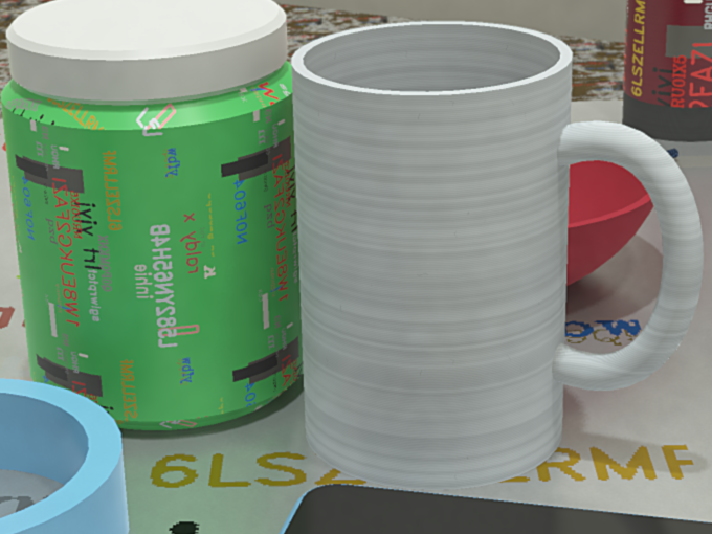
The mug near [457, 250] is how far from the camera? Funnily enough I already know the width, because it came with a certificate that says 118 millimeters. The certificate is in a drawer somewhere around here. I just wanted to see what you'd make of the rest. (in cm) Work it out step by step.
True size: about 11.8 cm (given)
Opposite edges: (300, 260), (701, 245)
Apparent size = sqrt((701 - 300)^2 + (260 - 245)^2) = 401 px
Focal length: about 1730 px
Depth = focal length * true size / apparent size = 1730 * 11.8 / 401 = 50.9 cm
